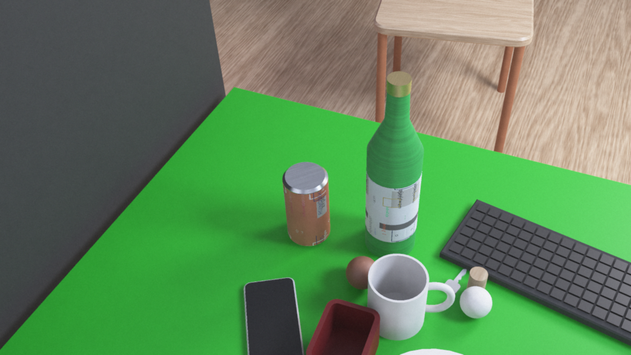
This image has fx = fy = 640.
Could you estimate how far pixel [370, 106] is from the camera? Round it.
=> 229 cm
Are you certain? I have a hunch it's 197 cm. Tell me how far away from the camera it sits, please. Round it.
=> 229 cm
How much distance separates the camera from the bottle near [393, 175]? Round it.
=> 84 cm
